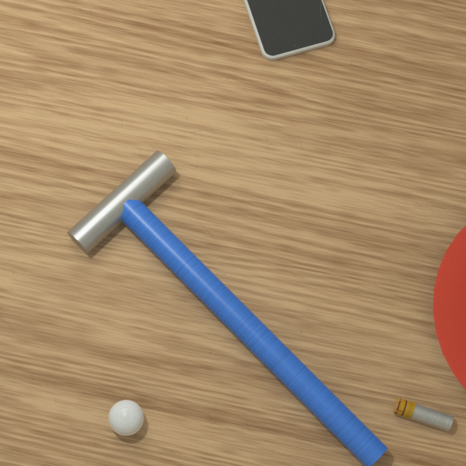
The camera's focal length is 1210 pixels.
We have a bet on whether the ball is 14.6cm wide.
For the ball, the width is 2.9cm.
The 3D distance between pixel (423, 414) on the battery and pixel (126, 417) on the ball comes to 25.6cm.
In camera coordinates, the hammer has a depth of 105.1cm.
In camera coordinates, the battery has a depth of 103.9cm.
